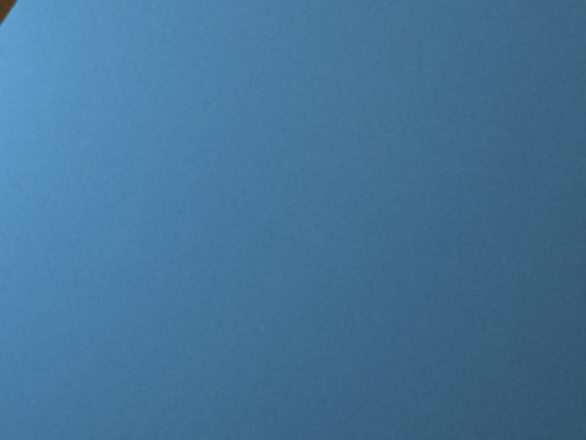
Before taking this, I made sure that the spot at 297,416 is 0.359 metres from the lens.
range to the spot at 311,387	0.358 metres
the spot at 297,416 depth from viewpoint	0.359 metres
